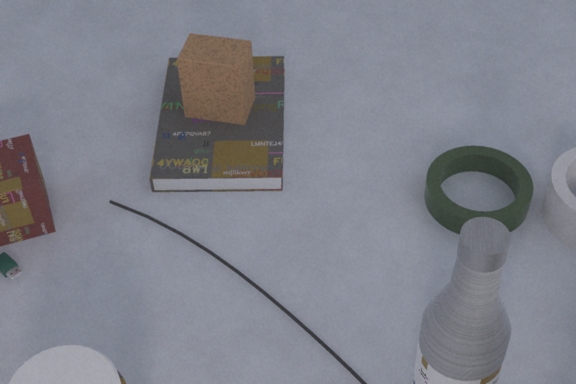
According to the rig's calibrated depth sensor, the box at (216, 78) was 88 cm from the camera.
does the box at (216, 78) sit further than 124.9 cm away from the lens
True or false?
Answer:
False
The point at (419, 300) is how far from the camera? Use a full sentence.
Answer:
Along the camera's viewing axis, the point at (419, 300) is 78.5 cm out.
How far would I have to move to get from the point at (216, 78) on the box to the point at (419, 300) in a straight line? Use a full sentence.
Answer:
As the crow flies, the point at (216, 78) on the box to the point at (419, 300) is 29.8 cm.
